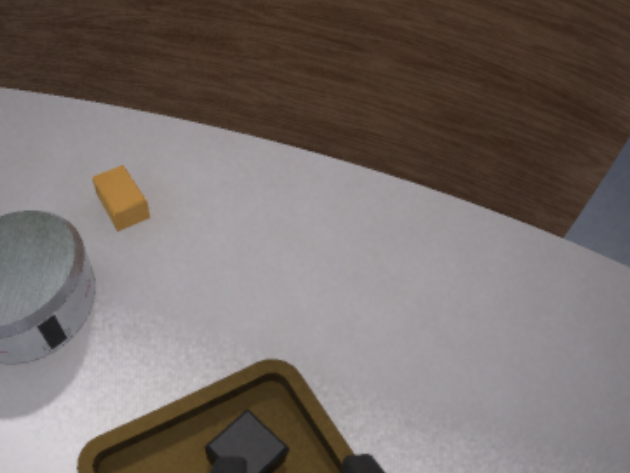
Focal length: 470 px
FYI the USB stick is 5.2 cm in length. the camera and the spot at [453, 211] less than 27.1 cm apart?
No.
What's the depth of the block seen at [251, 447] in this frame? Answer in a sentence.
The camera is separated from the block seen at [251, 447] by 17.2 cm.
